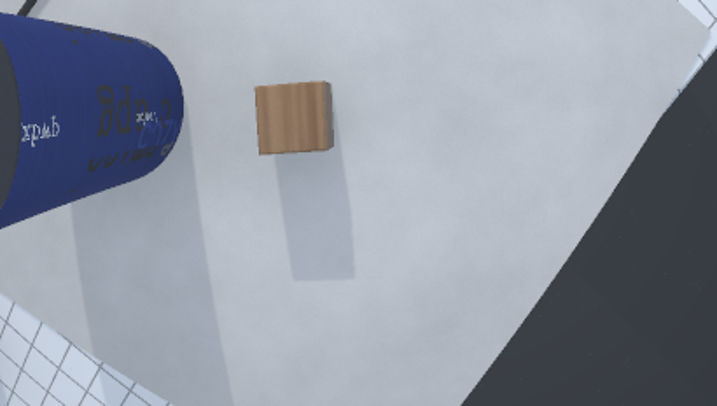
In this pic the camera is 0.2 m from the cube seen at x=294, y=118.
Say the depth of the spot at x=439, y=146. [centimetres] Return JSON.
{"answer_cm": 22.4}

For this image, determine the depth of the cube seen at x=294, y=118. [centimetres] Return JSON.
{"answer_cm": 20}

